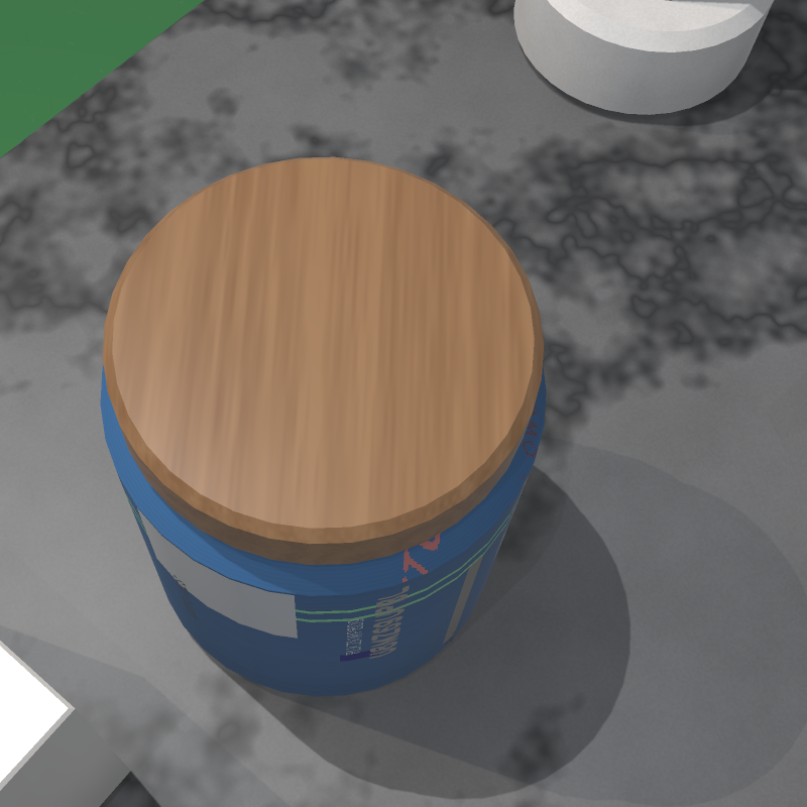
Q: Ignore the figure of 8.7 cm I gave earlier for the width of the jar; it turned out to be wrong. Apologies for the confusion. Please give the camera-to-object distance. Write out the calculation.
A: Actual size ~ 8.2 cm
Opposite edges: (104, 426), (543, 426)
Size in the image = 543 - 104 = 439 px
Focal length ~ 1200 px
Distance from the camera = focal length * actual size / size in the image = 1200 * 8.2 / 439 = 22.4 cm
